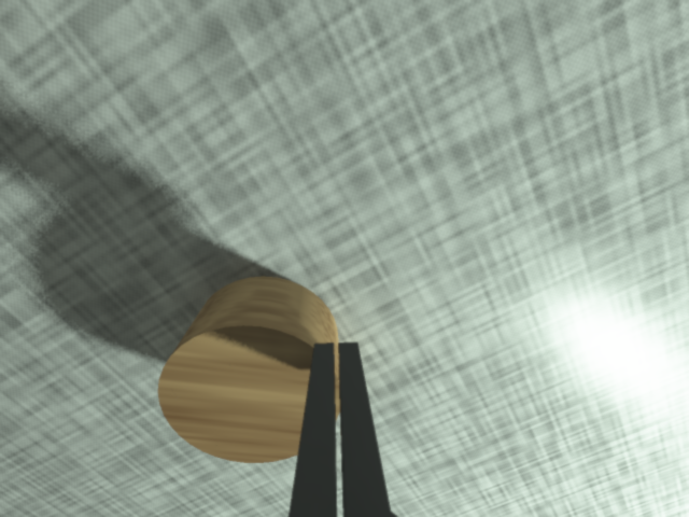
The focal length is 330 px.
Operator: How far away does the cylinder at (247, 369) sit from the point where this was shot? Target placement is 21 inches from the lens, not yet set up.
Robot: 4 inches
